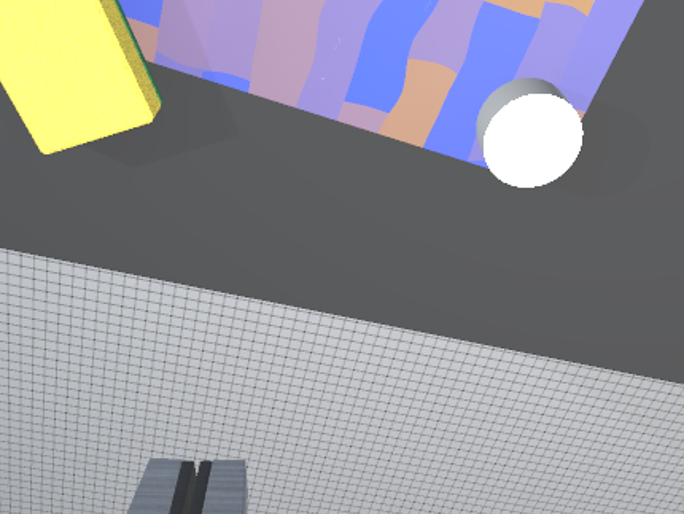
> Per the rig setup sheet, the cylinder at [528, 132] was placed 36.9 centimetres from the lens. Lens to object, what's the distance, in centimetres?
36.9 centimetres
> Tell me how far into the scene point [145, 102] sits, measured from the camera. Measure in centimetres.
36 centimetres
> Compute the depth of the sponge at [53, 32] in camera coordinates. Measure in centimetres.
34.3 centimetres
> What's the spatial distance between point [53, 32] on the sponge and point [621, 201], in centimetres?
30.3 centimetres
